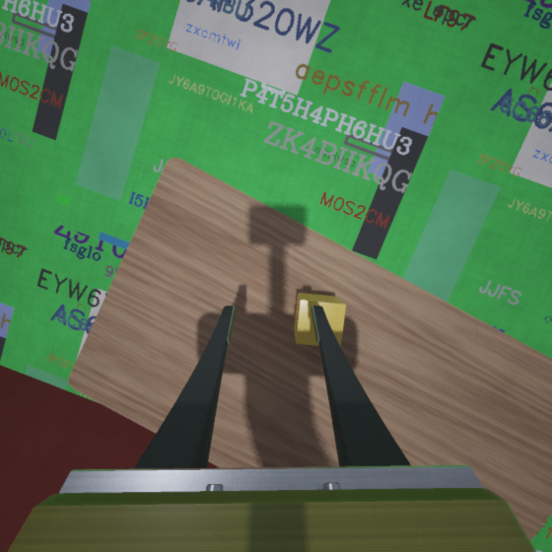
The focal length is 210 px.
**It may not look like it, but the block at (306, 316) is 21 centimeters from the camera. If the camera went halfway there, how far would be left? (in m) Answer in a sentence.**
That comes to 0.105 m.

